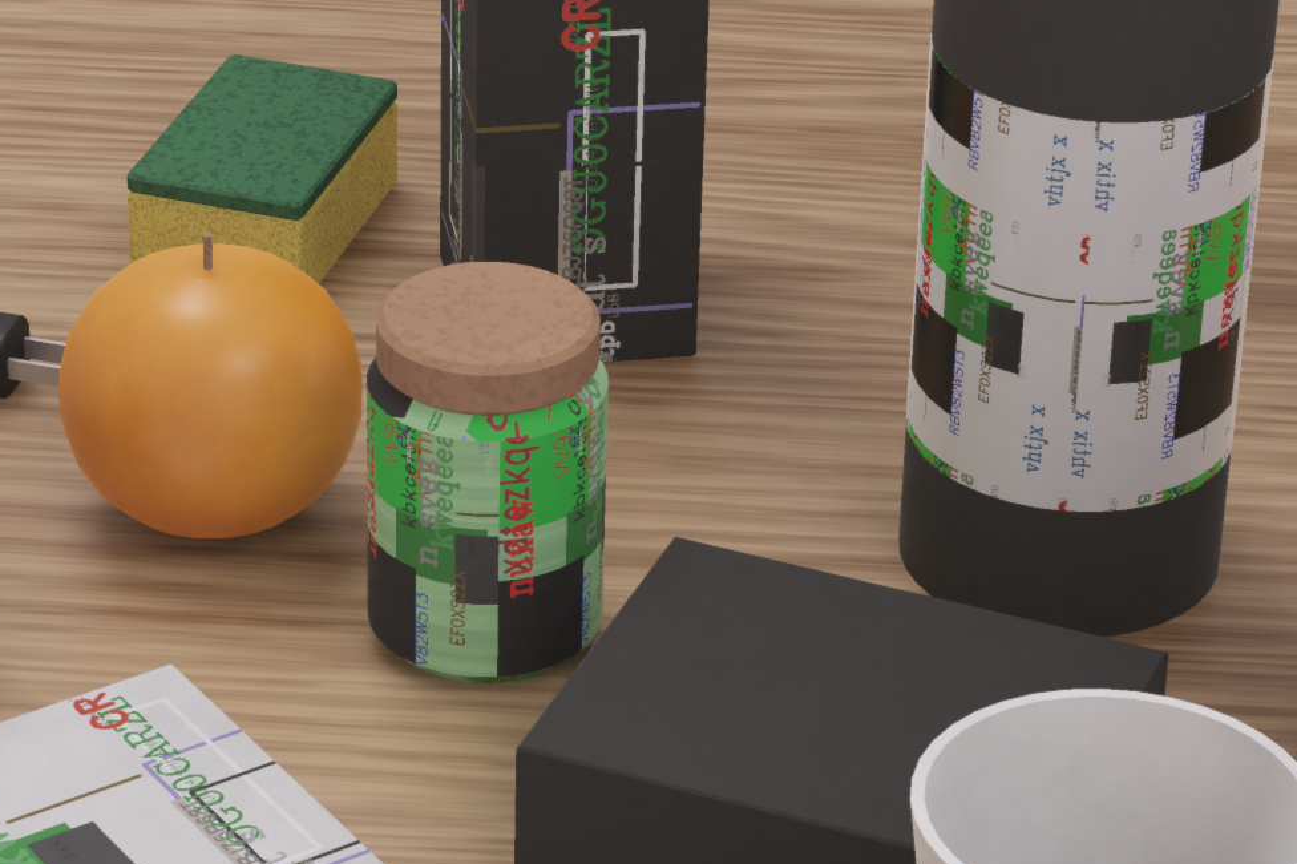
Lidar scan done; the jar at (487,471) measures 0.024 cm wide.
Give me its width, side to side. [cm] About 6.2 cm, going by the photo. Is 0.024 cm a typo?
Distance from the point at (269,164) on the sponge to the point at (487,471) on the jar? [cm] I'd say 24 cm.
